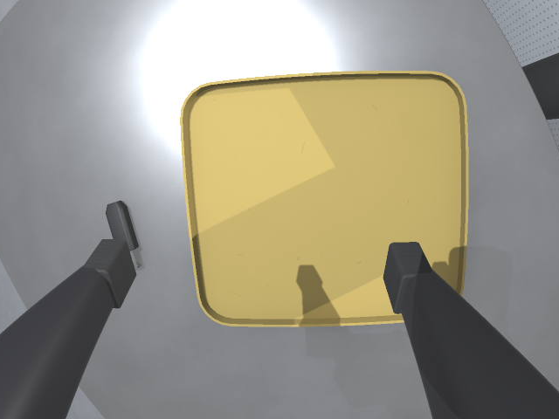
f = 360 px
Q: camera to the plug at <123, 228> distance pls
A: 260 millimetres
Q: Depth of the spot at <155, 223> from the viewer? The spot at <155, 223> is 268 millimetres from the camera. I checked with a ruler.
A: 268 millimetres
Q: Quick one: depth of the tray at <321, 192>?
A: 244 millimetres
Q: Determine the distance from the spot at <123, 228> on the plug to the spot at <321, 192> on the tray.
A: 153 millimetres
